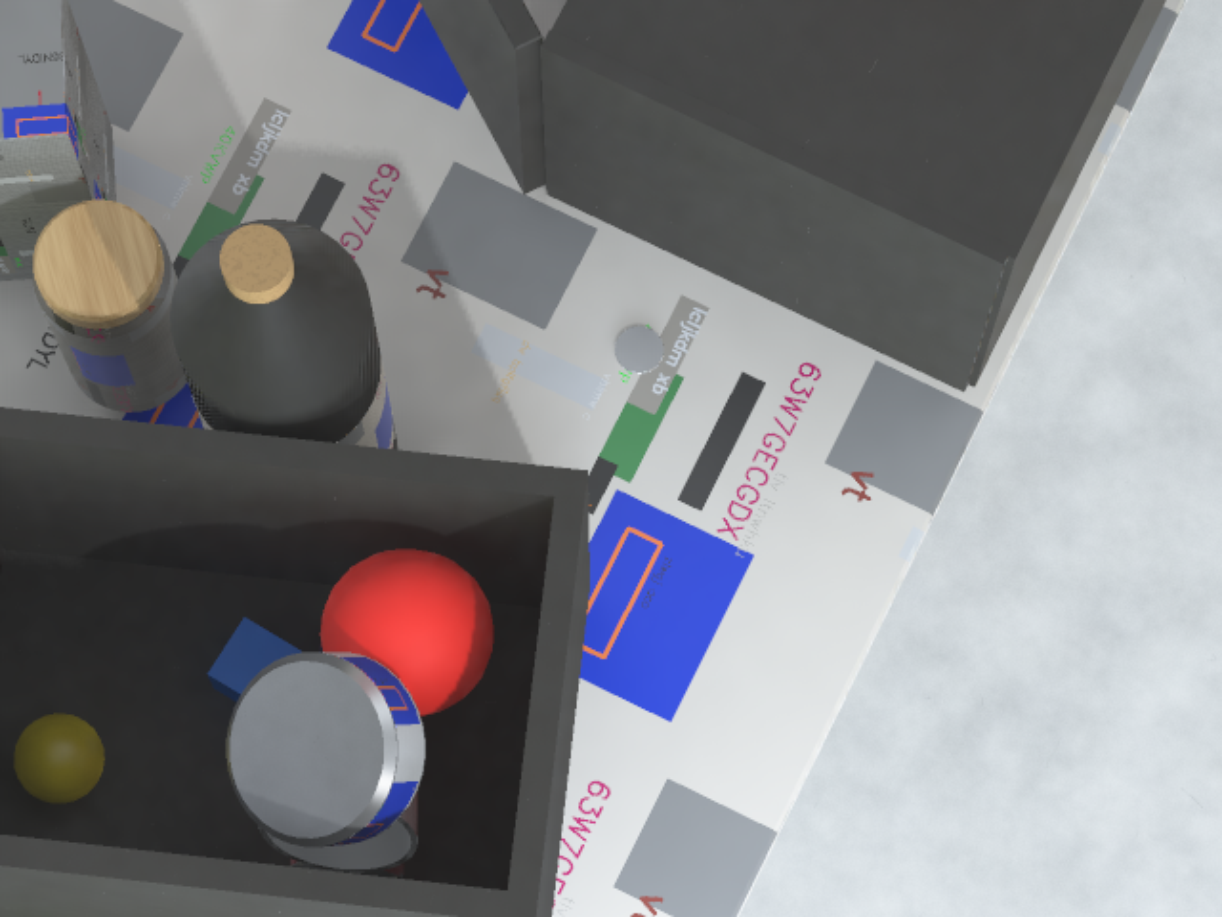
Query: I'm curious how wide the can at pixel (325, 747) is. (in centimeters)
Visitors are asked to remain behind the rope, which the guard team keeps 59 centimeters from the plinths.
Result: about 9 centimeters
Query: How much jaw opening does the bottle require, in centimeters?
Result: about 9 centimeters
